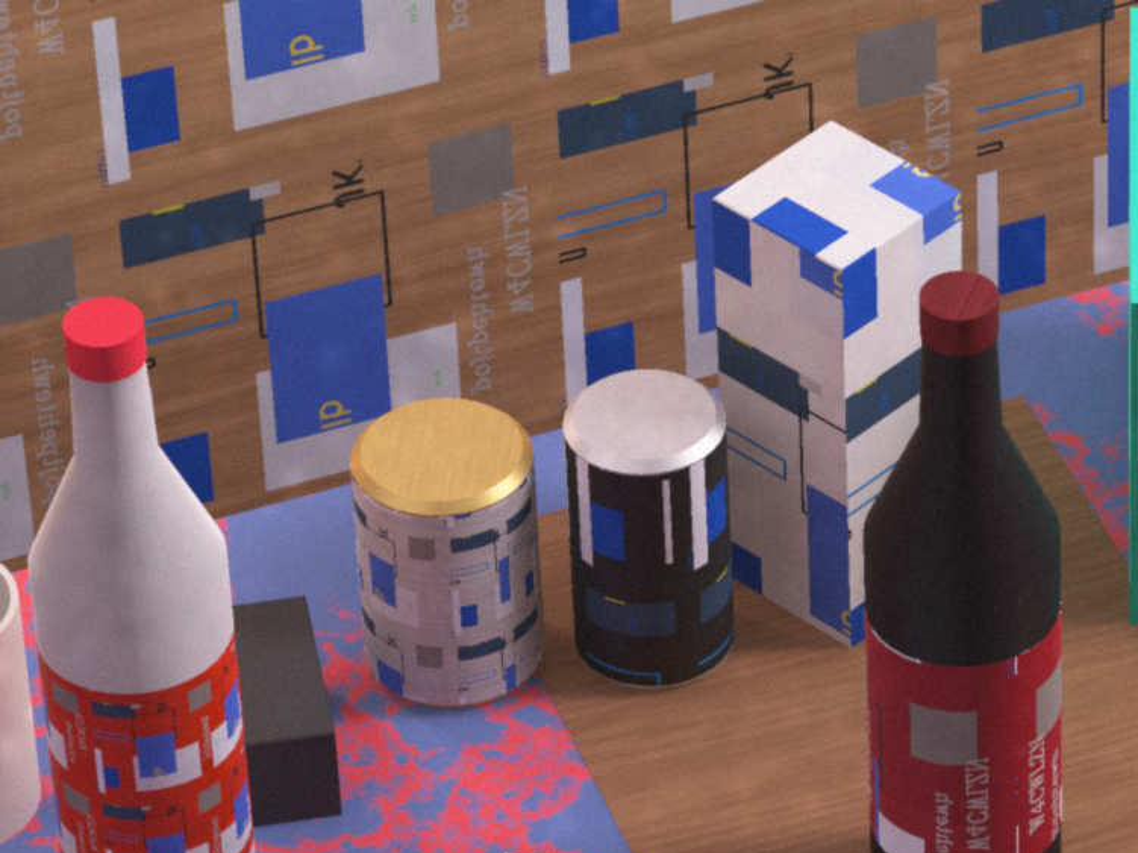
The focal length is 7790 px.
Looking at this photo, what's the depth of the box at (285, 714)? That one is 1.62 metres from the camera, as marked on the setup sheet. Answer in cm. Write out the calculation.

Depth ≈ 162.0 cm (given)
Answer: 162.0 cm
